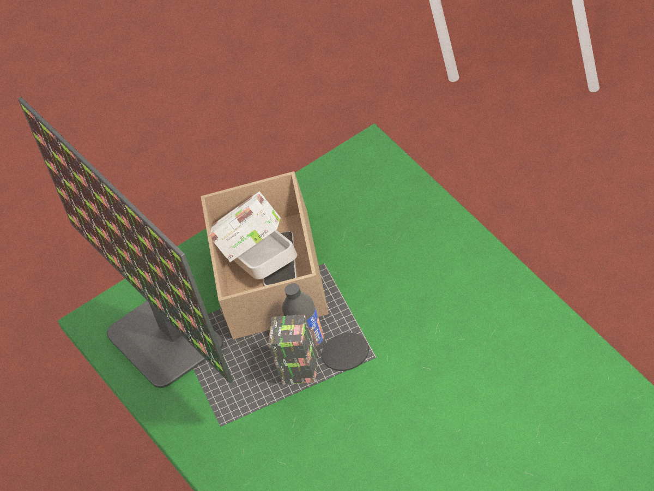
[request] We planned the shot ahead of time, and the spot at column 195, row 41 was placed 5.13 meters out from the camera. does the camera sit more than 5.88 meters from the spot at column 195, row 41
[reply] No
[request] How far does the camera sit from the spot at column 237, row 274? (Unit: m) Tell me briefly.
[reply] The depth is 3.84 meters.
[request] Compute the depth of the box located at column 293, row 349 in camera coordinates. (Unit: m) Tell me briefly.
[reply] 3.61 meters from the camera.
